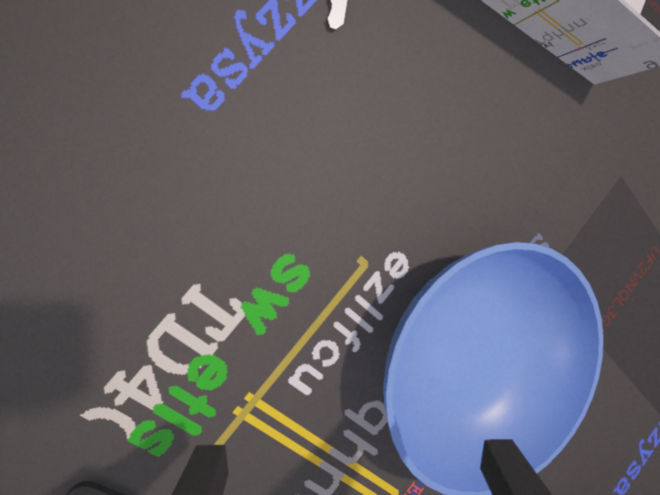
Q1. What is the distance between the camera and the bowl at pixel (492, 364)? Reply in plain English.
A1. The camera sees the bowl at pixel (492, 364) at a depth of 21.2 centimeters.

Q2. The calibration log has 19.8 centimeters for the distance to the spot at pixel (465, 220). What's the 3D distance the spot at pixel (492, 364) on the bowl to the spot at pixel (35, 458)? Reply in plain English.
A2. A string stretched from the spot at pixel (492, 364) on the bowl to the spot at pixel (35, 458) would measure 21.6 centimeters.

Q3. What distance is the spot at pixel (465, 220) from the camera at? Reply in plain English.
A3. The spot at pixel (465, 220) sits 19.8 centimeters from the camera.

